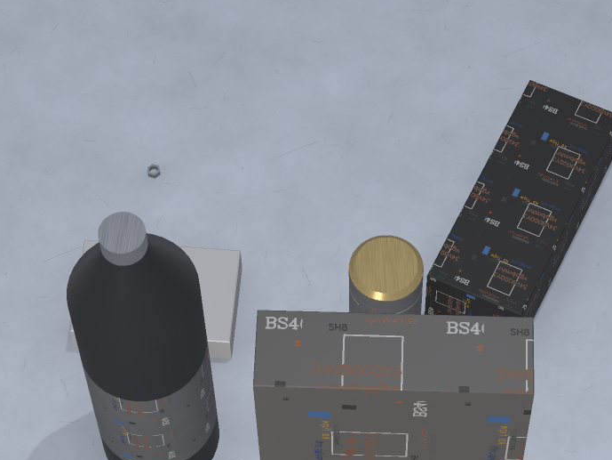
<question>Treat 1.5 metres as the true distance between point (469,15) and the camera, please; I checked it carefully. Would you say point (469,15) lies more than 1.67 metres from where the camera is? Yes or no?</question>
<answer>No.</answer>
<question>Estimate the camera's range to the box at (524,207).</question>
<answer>Roughly 1.36 metres.</answer>
